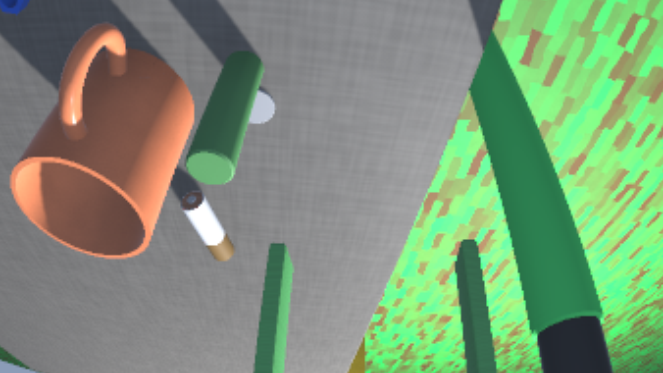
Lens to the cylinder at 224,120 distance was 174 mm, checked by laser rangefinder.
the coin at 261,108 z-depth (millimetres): 237
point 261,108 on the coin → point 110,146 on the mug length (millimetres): 91
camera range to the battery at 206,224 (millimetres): 297
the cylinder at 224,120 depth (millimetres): 174
